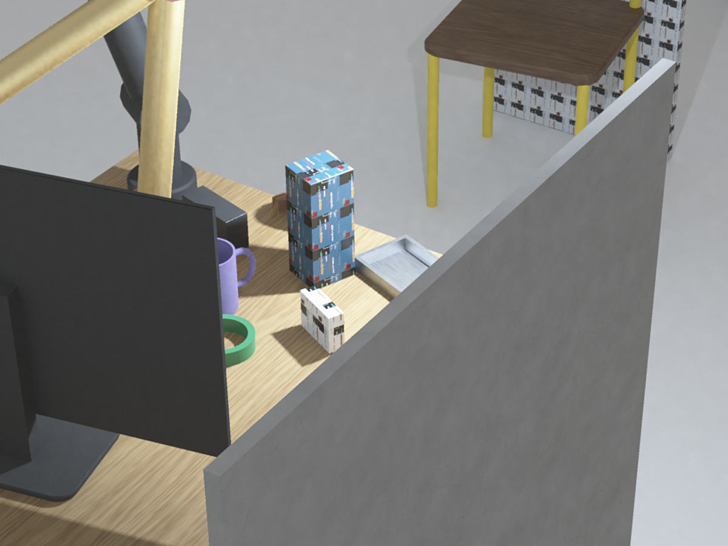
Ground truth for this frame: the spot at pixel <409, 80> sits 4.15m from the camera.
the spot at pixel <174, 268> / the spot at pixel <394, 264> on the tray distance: 0.55m
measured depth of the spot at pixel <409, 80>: 4.15m
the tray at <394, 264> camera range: 2.27m
